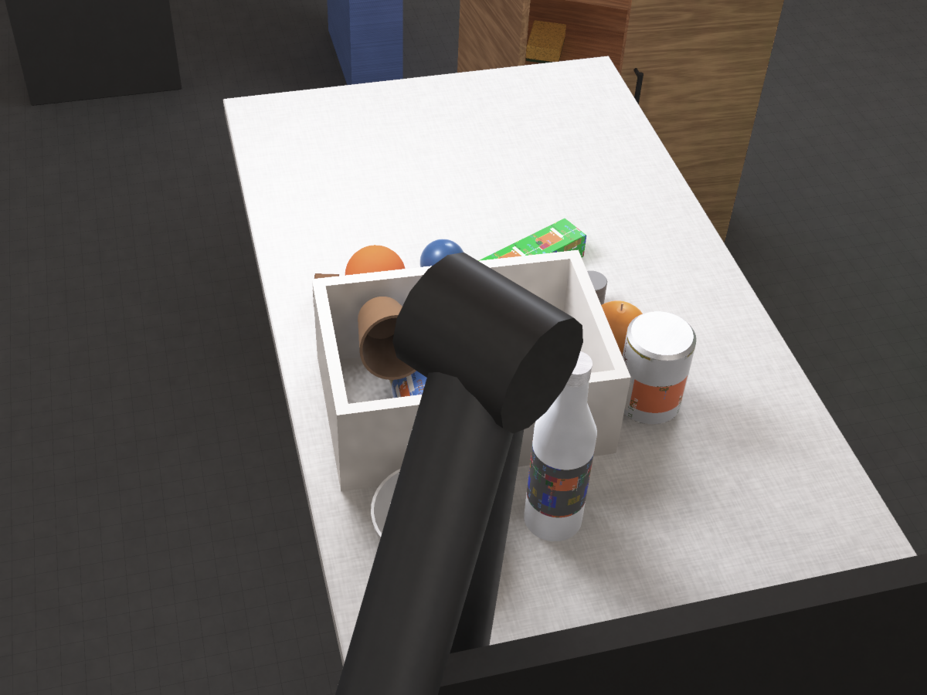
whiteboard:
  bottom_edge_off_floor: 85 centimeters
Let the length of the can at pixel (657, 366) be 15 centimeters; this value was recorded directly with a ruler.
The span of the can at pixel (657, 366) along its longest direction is 15 centimeters.
